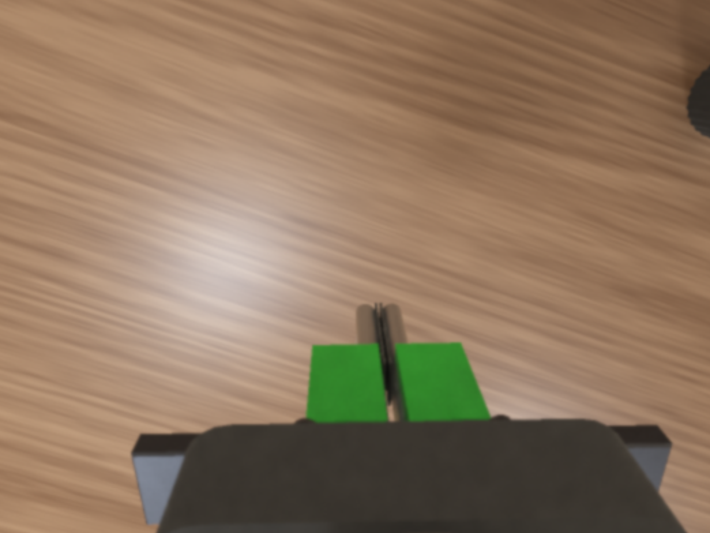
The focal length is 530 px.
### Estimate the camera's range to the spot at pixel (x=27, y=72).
The depth of the spot at pixel (x=27, y=72) is 7.9 inches.

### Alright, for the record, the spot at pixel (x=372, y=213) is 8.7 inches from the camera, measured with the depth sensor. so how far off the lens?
The spot at pixel (x=372, y=213) has a depth from the camera of 8.7 inches.

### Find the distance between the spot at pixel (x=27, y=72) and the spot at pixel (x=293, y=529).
The distance from the spot at pixel (x=27, y=72) to the spot at pixel (x=293, y=529) is 8.1 inches.

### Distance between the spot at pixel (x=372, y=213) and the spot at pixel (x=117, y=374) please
Straight-line distance, the spot at pixel (x=372, y=213) to the spot at pixel (x=117, y=374): 5.6 inches.

